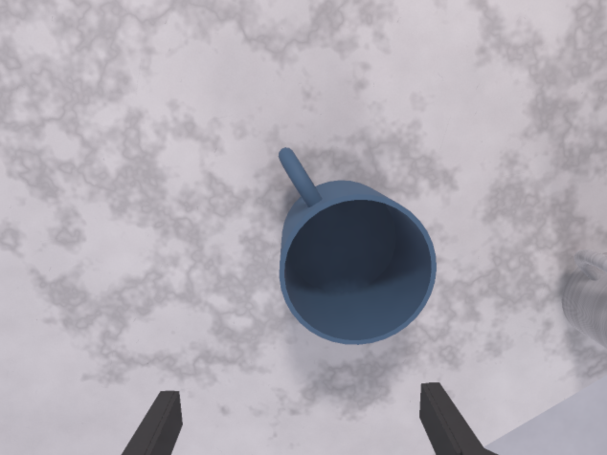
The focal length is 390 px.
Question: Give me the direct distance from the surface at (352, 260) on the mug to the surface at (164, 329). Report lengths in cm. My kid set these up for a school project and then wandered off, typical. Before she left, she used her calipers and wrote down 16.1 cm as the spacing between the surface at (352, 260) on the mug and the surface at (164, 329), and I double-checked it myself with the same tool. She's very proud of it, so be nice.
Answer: 16.1 cm

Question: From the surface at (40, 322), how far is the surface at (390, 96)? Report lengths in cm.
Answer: 32.1 cm

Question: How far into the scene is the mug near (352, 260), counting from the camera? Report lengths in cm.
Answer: 30.3 cm

